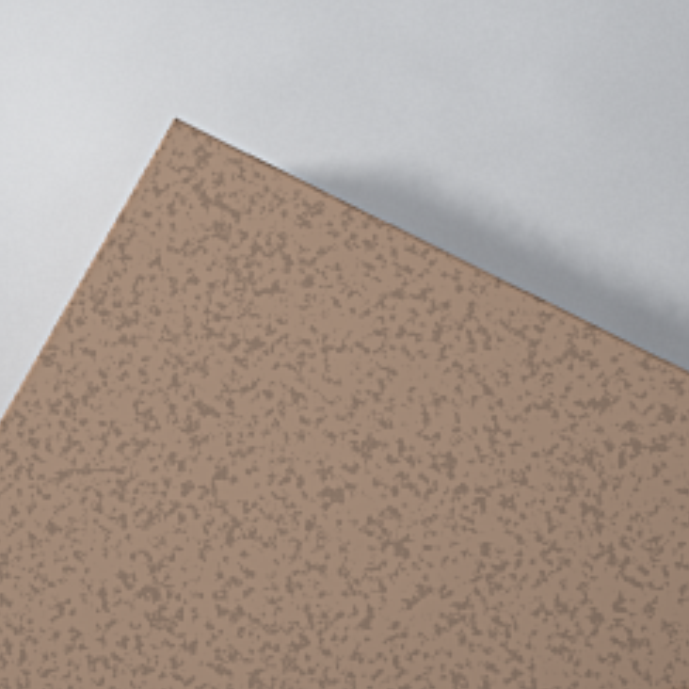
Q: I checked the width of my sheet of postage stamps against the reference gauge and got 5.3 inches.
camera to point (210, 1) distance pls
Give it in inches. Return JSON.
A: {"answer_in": 8.2}
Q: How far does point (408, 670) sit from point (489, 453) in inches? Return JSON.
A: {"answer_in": 1.4}
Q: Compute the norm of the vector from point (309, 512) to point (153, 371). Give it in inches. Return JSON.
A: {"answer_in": 1.4}
